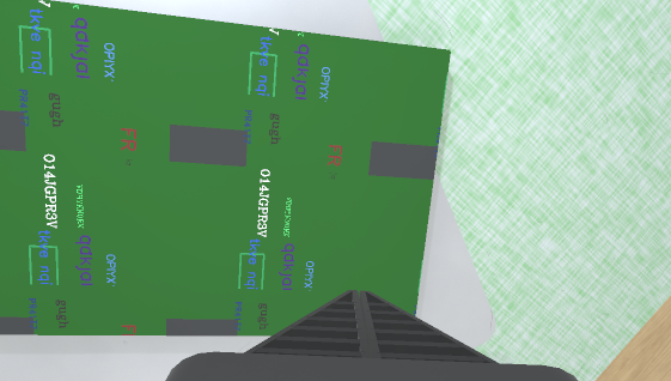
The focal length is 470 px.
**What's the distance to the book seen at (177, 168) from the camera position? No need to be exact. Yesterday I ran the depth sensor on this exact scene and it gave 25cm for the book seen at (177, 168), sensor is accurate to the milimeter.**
25cm.

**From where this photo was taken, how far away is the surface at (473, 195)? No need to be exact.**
Approx. 30cm.

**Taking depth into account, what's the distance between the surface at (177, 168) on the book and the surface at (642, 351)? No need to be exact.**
Approx. 168cm.

